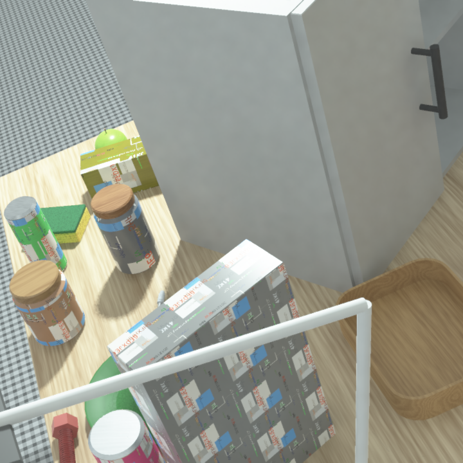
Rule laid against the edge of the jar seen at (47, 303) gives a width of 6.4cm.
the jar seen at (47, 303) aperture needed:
6.4cm.
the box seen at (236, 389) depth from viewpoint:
74.1cm.
